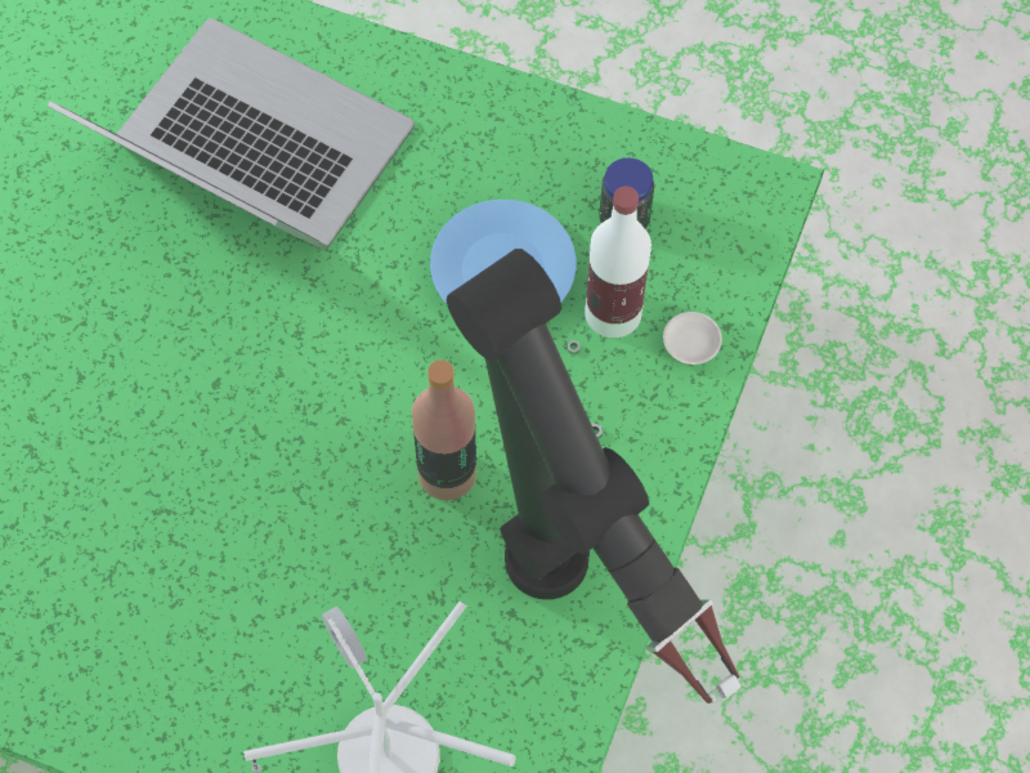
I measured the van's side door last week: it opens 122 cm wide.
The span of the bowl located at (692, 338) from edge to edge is 7 cm.
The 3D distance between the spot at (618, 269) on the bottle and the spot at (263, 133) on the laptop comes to 60 cm.
